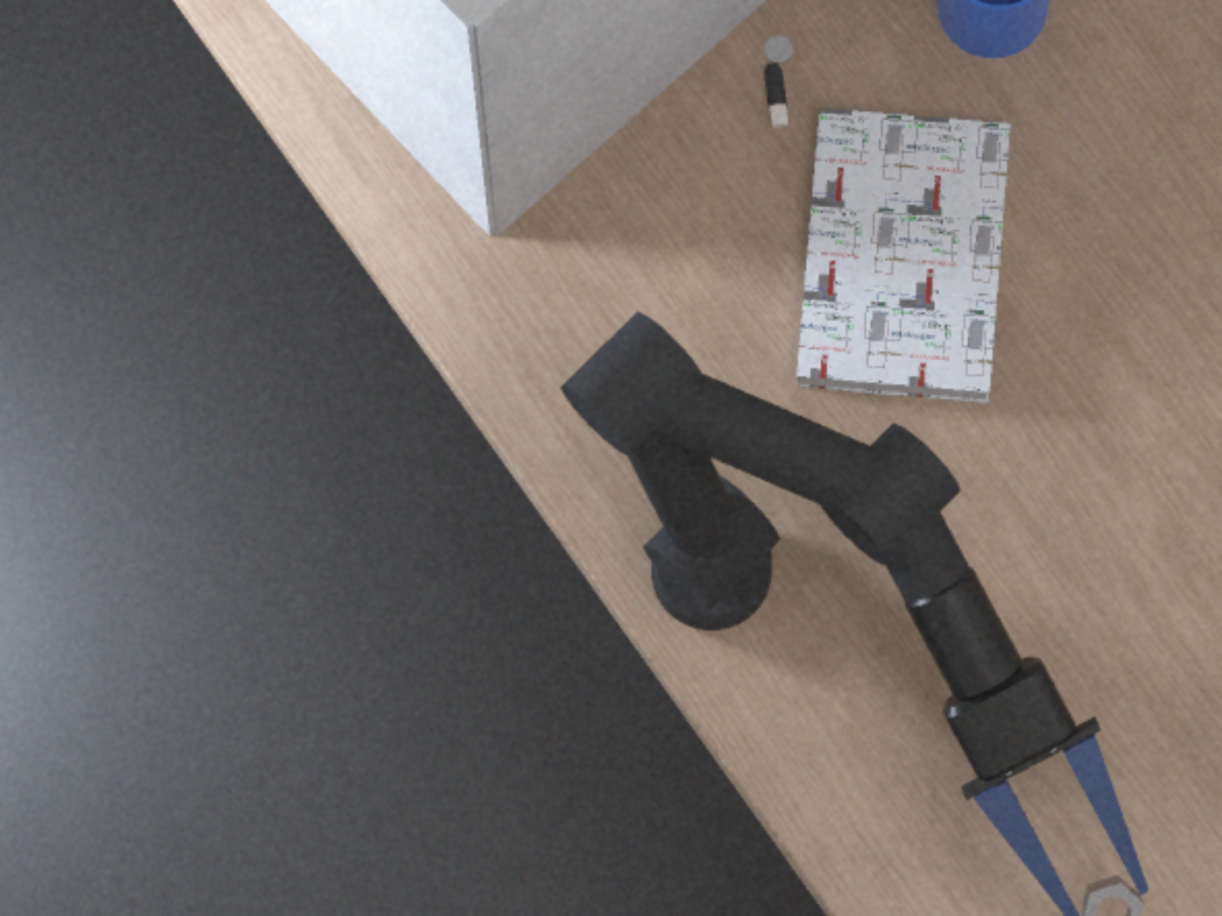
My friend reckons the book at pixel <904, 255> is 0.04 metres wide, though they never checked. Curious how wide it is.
About 0.14 metres.
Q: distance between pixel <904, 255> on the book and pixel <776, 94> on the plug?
About 0.16 metres.
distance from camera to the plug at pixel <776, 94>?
About 4.85 metres.
